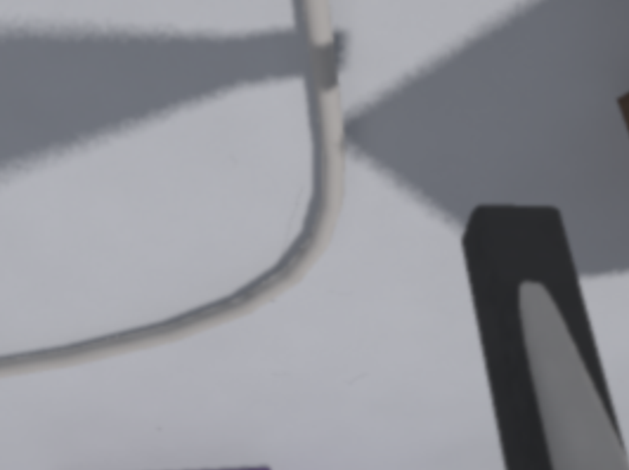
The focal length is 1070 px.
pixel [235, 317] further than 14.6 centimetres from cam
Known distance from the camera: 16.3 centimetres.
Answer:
Yes
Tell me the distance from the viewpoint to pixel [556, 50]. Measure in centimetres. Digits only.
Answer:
12.7
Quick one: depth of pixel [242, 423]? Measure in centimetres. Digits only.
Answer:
19.6
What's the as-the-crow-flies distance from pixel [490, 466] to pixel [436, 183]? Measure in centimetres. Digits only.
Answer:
8.5
